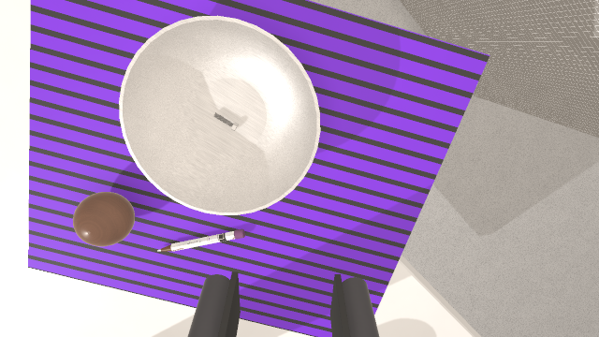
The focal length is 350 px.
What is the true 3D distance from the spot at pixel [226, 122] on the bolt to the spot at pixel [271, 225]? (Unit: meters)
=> 0.127
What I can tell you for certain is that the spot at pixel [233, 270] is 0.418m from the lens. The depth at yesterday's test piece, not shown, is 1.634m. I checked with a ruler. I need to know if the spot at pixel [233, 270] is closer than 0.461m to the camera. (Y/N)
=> Y.
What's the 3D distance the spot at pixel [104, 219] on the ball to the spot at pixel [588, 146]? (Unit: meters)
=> 1.451
